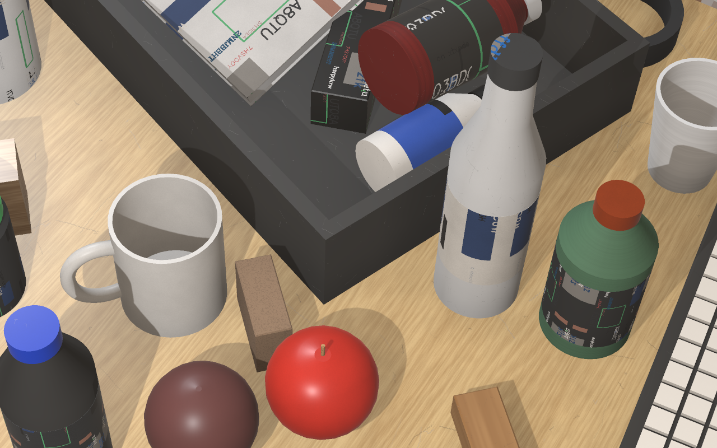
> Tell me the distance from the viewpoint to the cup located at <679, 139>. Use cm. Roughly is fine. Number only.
100
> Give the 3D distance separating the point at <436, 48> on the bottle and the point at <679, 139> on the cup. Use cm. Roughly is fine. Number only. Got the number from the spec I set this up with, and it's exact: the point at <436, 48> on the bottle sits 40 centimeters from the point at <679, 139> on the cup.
40
